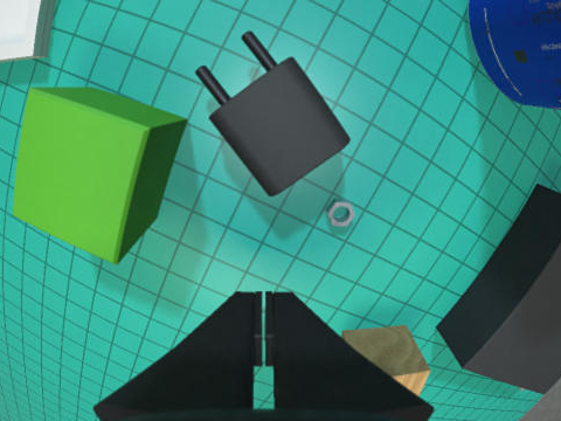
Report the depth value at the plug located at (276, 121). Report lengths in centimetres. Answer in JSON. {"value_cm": 9.3}
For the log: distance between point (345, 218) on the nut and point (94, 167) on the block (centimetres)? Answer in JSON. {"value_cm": 9.1}
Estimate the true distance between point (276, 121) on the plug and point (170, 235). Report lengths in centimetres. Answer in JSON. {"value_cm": 6.7}
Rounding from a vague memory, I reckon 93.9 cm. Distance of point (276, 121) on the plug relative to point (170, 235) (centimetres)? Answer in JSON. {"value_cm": 6.7}
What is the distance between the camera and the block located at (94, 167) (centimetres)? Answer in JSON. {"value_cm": 7.5}
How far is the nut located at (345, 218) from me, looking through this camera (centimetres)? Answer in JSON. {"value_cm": 12.4}
